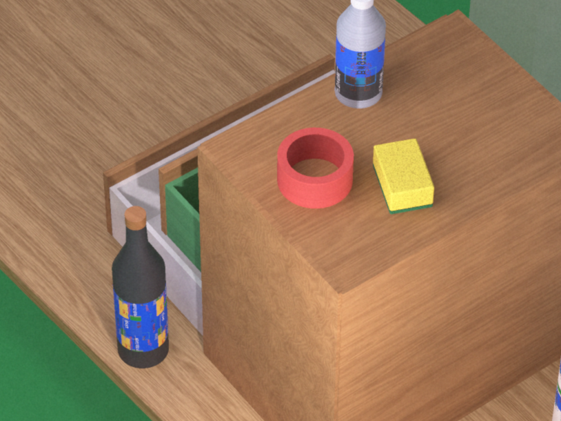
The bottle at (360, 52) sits 3.32 m from the camera.
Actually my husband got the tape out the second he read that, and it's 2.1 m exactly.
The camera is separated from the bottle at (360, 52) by 2.1 m.
